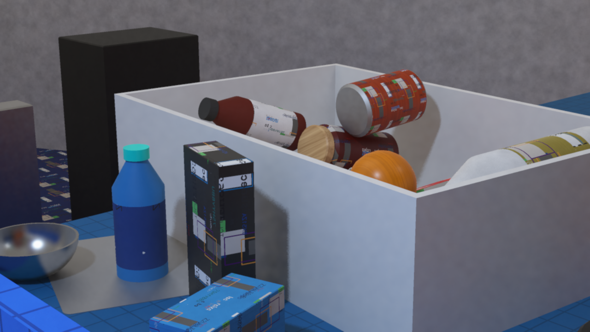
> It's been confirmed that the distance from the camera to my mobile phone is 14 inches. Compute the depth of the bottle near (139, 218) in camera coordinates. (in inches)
approximately 42.3 inches
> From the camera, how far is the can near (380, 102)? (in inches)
approximately 49.2 inches
